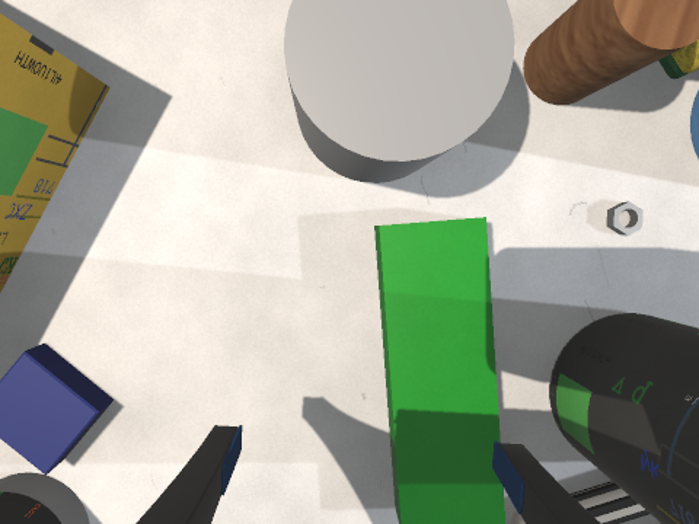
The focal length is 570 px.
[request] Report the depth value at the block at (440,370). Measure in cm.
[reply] 18.1
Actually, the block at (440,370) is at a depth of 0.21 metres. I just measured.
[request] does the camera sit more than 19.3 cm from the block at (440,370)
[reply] Yes
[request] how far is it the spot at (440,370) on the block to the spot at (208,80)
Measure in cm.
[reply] 14.2
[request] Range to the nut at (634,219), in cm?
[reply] 22.7
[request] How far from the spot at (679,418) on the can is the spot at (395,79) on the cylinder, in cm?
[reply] 11.6
